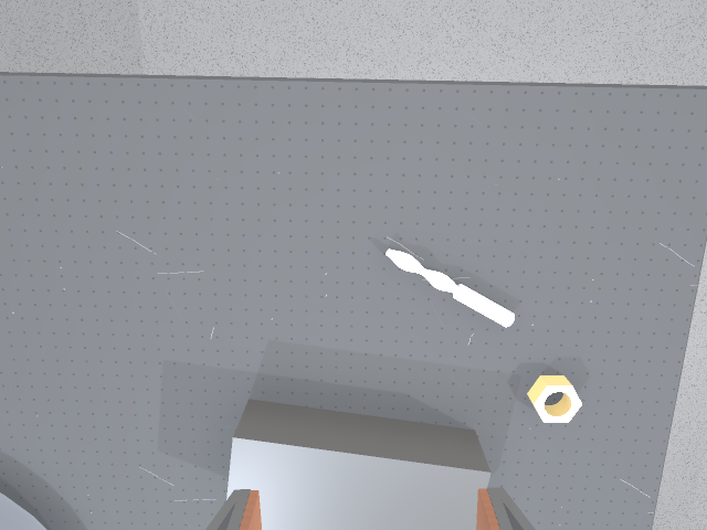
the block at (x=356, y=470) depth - 30 centimetres
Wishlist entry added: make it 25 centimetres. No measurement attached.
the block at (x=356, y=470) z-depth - 30 centimetres
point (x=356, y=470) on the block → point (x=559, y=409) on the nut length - 13 centimetres
